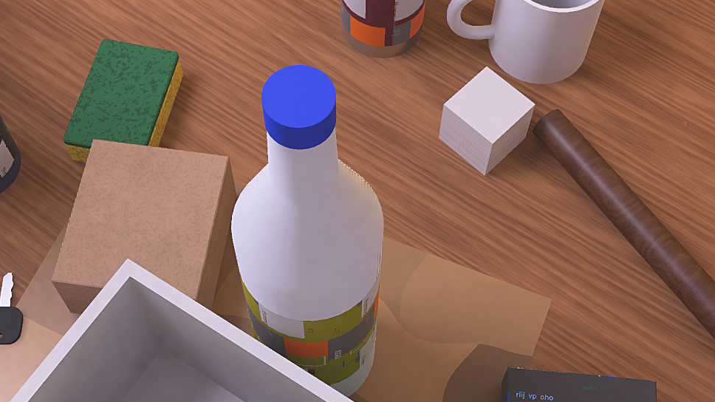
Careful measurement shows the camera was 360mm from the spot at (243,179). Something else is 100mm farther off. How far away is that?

460mm

